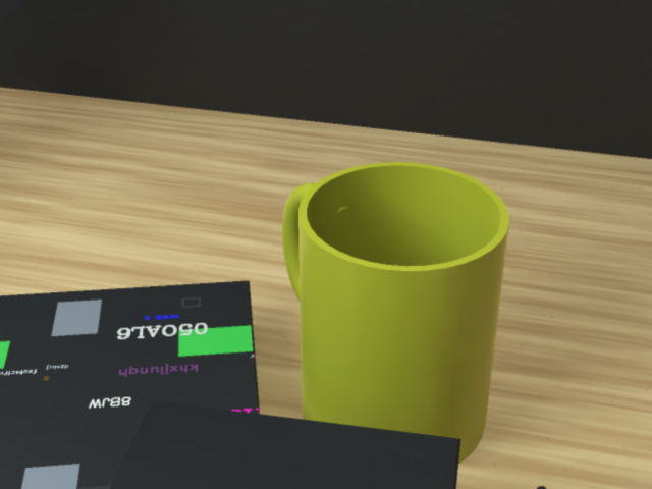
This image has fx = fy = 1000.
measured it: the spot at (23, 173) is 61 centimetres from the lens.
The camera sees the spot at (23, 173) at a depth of 61 centimetres.
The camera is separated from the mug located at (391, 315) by 35 centimetres.
